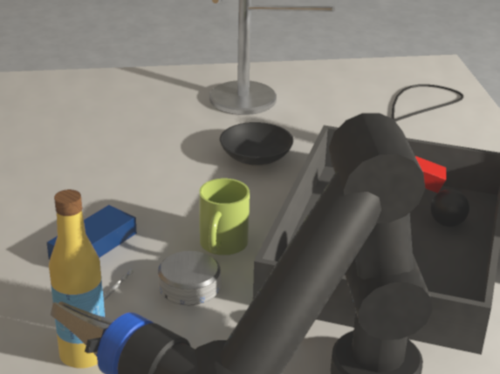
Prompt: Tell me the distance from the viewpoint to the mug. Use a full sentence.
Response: Measured from the camera, the mug is 1.29 meters away.

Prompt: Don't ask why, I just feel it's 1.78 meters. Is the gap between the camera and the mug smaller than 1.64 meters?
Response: Yes

